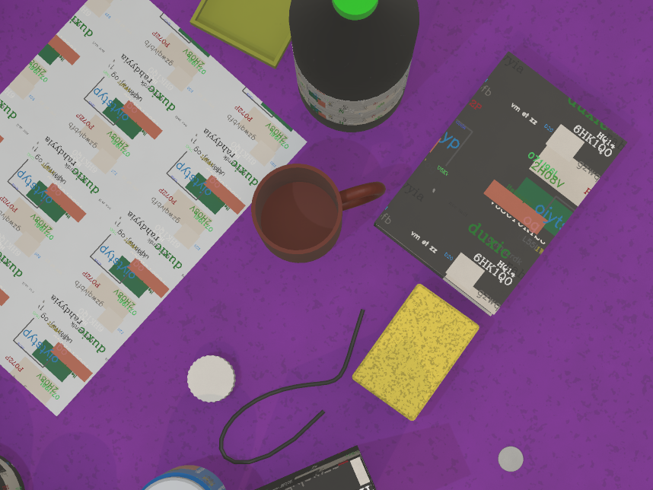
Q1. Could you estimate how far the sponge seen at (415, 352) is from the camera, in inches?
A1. 51.9 inches

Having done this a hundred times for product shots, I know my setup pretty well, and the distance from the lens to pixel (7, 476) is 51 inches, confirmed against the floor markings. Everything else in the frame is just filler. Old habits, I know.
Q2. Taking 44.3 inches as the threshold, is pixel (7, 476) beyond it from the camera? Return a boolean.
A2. True

